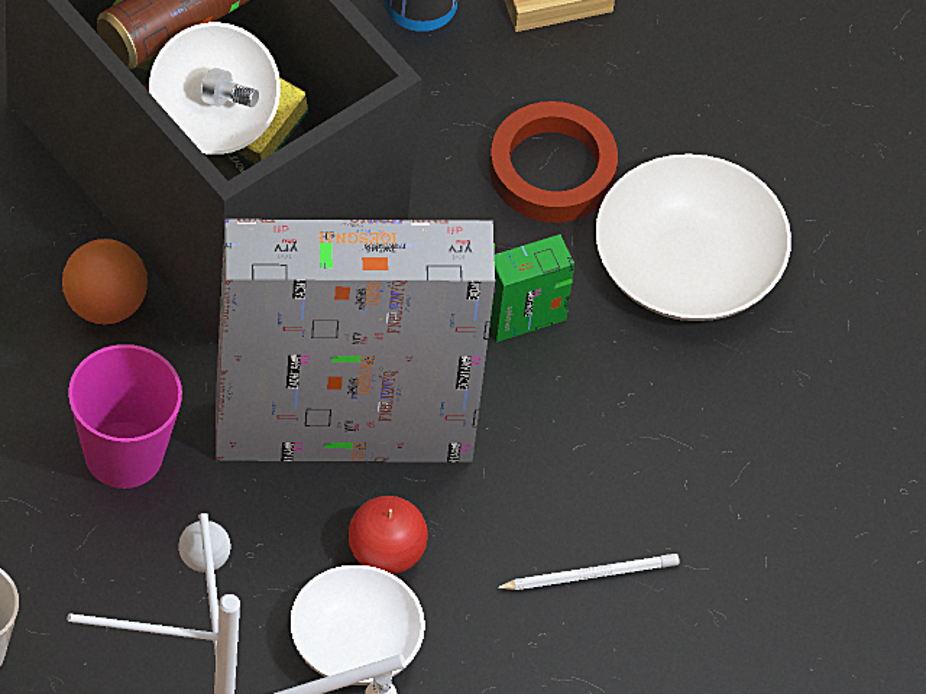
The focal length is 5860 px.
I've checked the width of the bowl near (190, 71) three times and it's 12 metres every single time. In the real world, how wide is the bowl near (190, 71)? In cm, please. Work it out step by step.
12 metres can't be right, so I'll go by the picture.
Depth ≈ 481.8 cm
Edges: (176, 122), (263, 45)
Span in the image = sqrt((263 - 176)^2 + (122 - 45)^2) = 116 px
True span = depth * span in the image / focal length = 481.8 * 116 / 5860 = 9.5 cm
